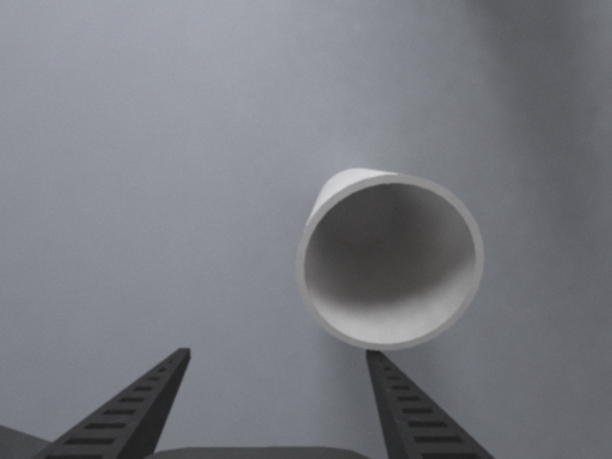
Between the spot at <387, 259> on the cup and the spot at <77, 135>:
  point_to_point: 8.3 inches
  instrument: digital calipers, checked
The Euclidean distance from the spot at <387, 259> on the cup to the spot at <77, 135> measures 8.3 inches.
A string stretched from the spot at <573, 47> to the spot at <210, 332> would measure 11.9 inches.
